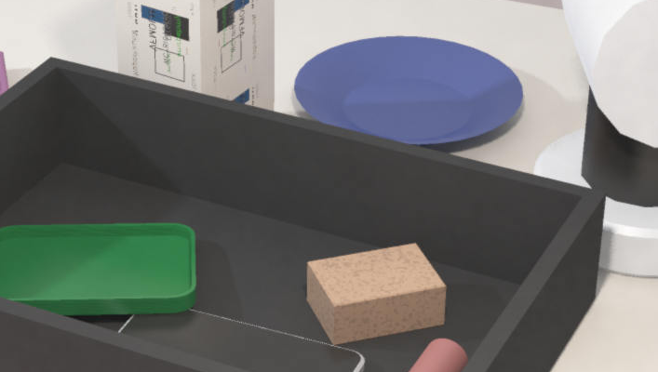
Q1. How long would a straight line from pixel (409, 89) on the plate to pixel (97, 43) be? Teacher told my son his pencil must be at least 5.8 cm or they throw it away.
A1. 24.3 cm.

